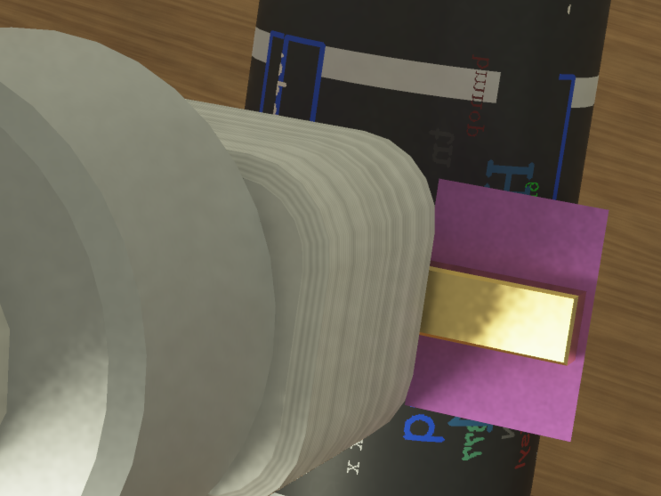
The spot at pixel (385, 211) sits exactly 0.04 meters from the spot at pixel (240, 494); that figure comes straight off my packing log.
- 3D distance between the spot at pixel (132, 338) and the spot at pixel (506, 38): 0.17 meters
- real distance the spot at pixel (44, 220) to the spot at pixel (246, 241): 0.03 meters
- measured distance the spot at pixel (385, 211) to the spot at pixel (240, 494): 0.04 meters
